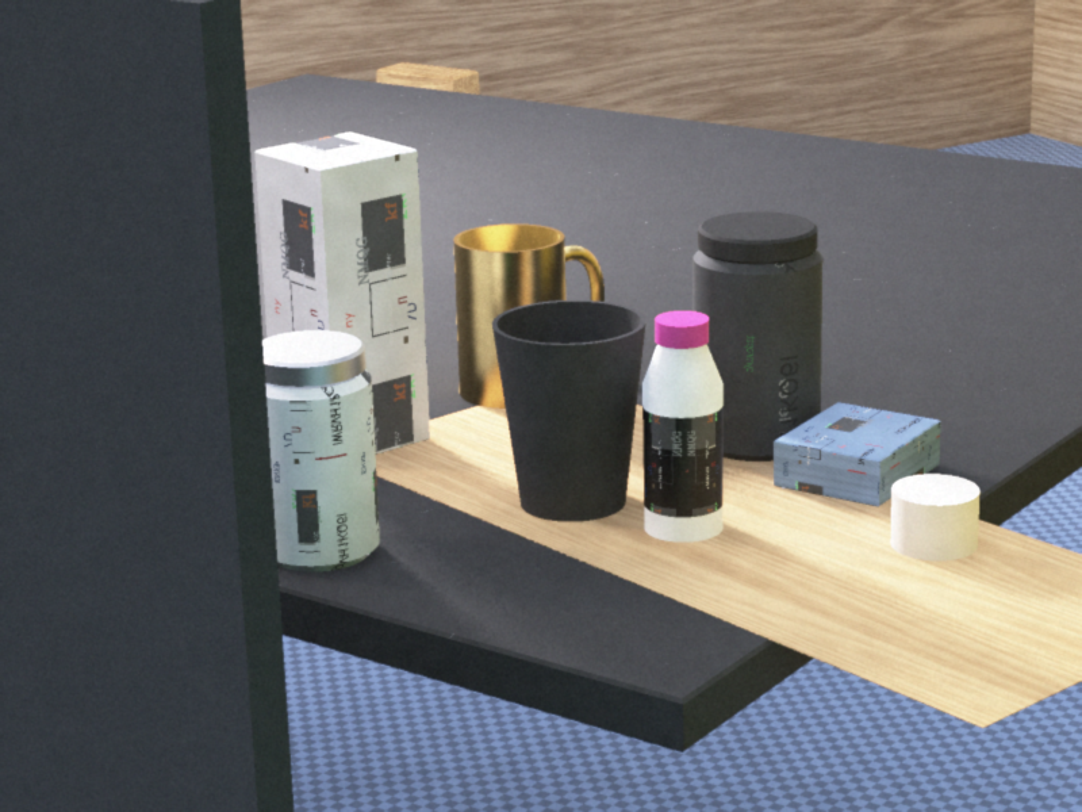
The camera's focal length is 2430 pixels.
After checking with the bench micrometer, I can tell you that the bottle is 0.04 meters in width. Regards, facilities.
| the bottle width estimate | 0.04 meters |
